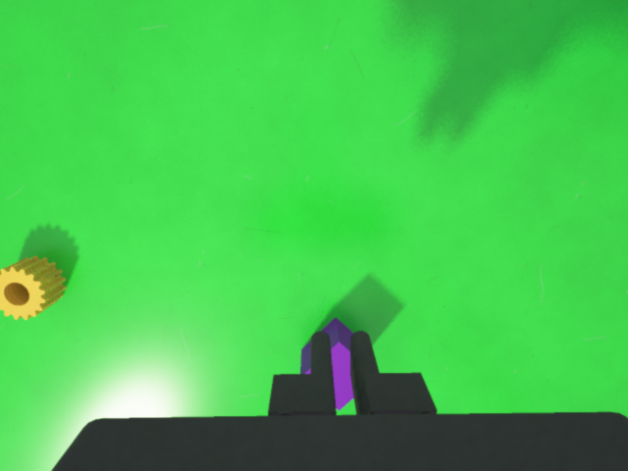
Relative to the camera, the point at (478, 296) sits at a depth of 0.24m.
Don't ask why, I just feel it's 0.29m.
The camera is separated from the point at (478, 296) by 0.24m.
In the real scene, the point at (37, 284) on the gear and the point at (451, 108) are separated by 0.23m, point to point.
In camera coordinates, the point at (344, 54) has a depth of 0.21m.
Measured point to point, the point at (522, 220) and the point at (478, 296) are 0.05m apart.
